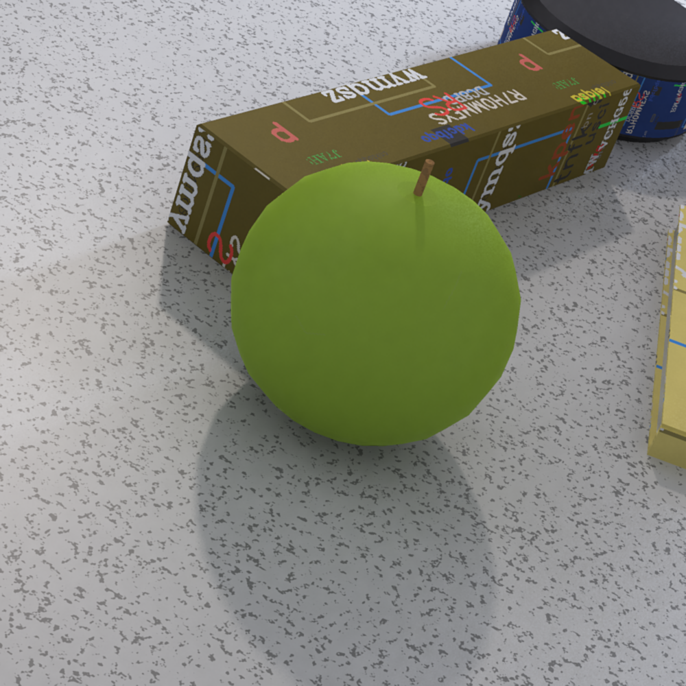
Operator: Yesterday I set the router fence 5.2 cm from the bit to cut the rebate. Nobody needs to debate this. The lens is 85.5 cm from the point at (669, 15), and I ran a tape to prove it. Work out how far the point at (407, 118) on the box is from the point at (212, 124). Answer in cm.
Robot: 8.2
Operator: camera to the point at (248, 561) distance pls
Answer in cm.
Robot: 53.9
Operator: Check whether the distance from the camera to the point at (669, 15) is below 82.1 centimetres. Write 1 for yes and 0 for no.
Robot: 0
